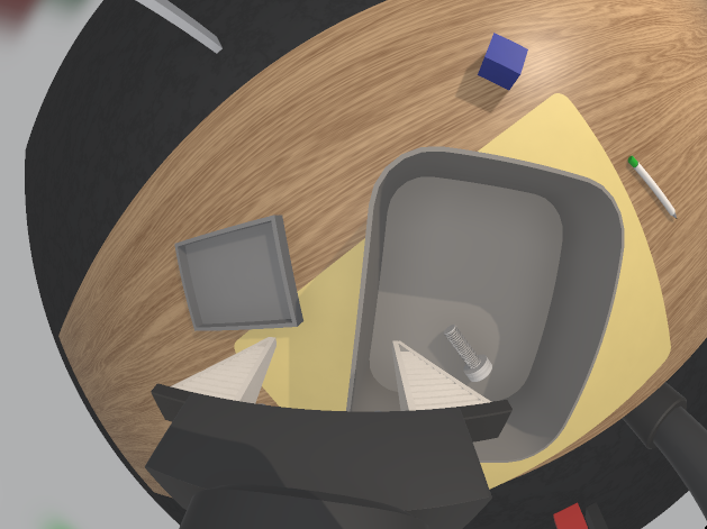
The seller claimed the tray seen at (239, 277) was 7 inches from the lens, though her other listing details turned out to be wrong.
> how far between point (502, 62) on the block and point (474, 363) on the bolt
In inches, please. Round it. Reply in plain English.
As the crow flies, point (502, 62) on the block to point (474, 363) on the bolt is 9 inches.
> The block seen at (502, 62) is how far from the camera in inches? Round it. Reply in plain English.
The camera is separated from the block seen at (502, 62) by 6 inches.
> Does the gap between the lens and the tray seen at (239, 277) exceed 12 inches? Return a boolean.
False
